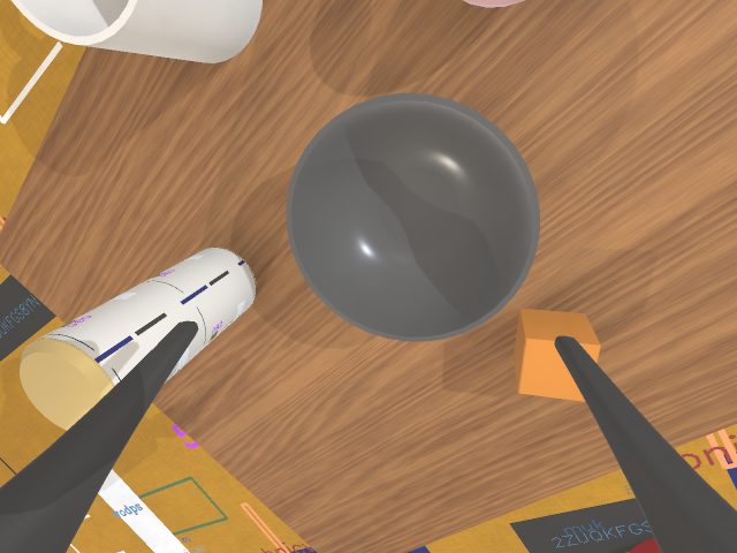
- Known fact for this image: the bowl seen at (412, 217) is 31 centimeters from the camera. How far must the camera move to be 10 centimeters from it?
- 21 centimeters.
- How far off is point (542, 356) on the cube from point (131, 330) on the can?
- Around 26.8 centimeters.
